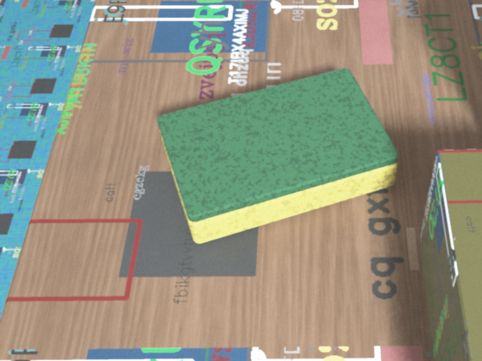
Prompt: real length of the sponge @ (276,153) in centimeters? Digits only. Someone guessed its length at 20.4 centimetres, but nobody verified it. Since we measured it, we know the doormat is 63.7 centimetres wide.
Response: 10.9

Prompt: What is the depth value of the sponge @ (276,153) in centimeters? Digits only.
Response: 36.3

